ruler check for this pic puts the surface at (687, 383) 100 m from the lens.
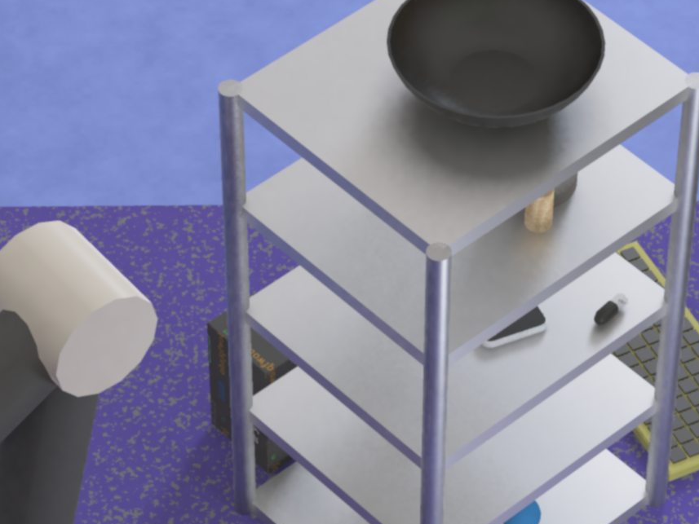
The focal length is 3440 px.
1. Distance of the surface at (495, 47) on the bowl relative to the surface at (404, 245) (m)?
0.2 m.
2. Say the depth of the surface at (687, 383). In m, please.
Roughly 3.53 m. The 100 m figure must have the wrong number or unit.
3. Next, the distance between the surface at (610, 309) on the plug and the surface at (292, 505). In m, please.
0.42 m.
